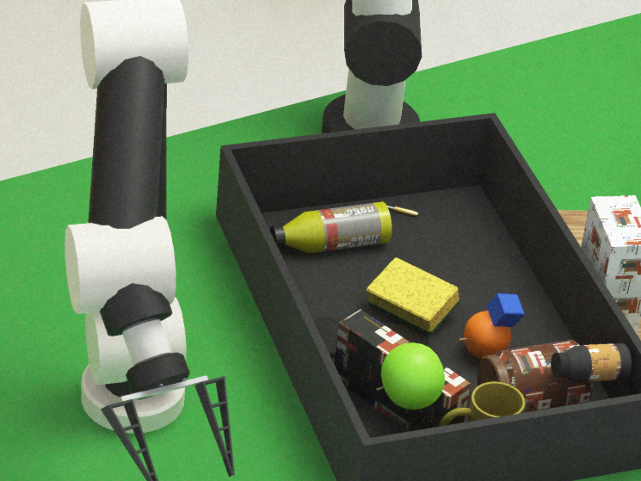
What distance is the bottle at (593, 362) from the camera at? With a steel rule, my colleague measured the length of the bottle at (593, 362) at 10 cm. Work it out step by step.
Actual span: about 10.0 cm (from the question)
Edge pixels: (550, 365), (630, 361)
Apparent span = sqrt((630 - 550)^2 + (365 - 361)^2) = 80 px
Focal length: about 2250 px
Distance from the camera = focal length * actual span / apparent span = 2250 * 10.0 / 80 = 281.2 cm
